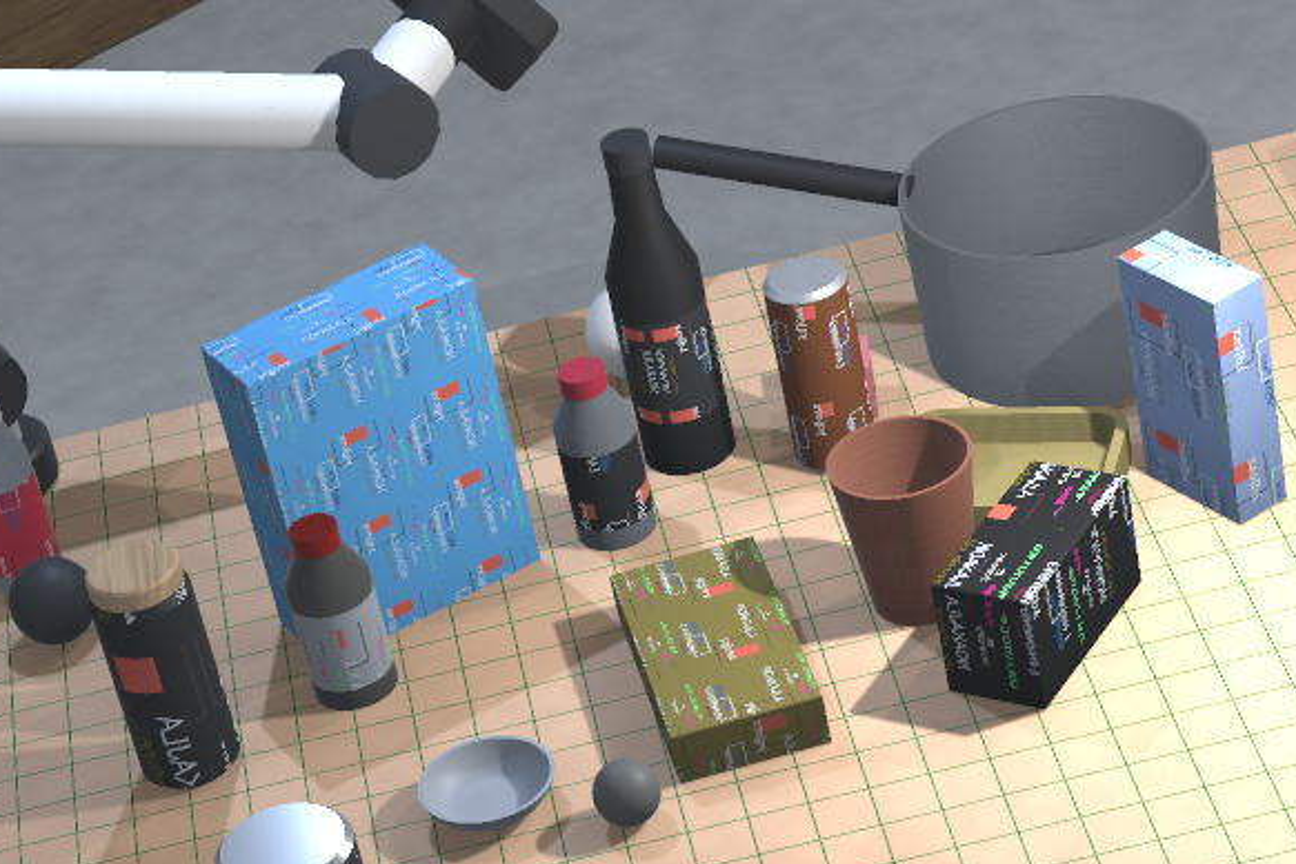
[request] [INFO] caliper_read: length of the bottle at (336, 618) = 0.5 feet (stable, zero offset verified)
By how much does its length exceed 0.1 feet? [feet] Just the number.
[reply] 0.4
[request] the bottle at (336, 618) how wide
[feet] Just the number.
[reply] 0.2
